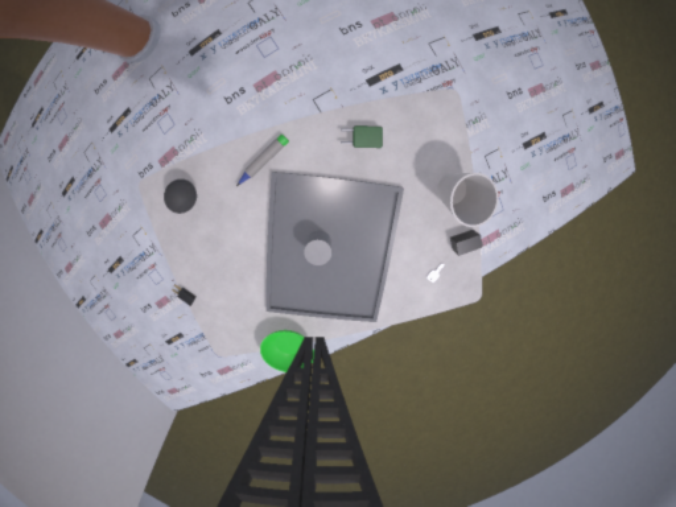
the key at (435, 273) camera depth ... 505 mm
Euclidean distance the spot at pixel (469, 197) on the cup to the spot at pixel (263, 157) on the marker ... 332 mm
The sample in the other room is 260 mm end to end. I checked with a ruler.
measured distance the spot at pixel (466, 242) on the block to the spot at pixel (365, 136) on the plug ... 238 mm
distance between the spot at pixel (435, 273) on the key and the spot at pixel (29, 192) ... 951 mm
